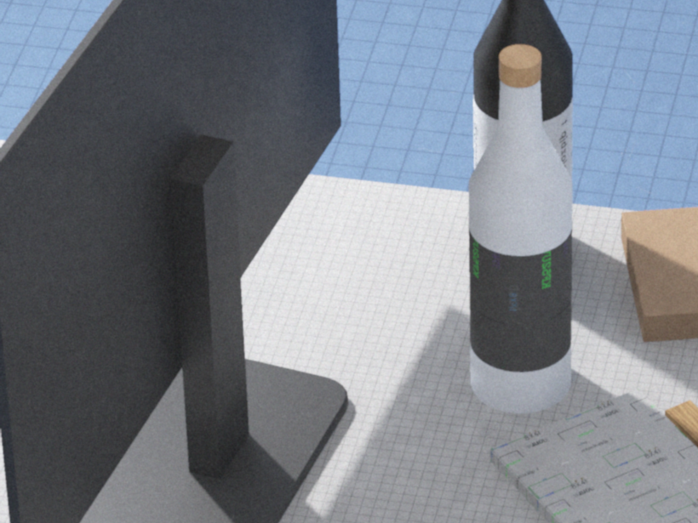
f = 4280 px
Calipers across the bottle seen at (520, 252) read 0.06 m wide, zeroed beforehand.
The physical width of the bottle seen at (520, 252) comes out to 0.06 m.
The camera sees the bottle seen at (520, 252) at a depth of 2.51 m.
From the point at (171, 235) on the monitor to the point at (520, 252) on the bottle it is 0.22 m.
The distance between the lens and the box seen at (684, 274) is 2.65 m.
